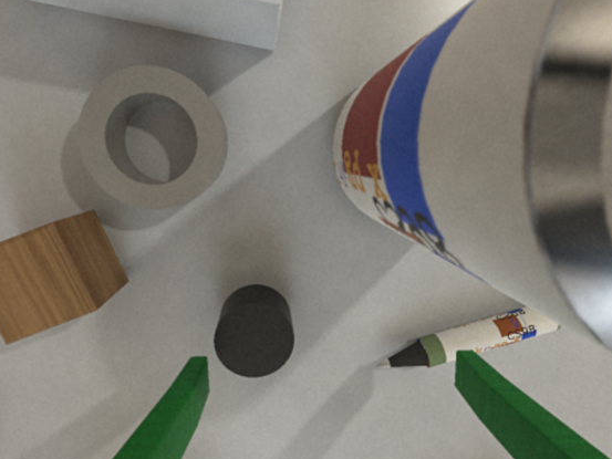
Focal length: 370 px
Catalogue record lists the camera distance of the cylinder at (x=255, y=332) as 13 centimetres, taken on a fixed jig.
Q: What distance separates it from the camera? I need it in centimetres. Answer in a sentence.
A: Relative to the camera, the cylinder at (x=255, y=332) sits at a depth of 13 centimetres.
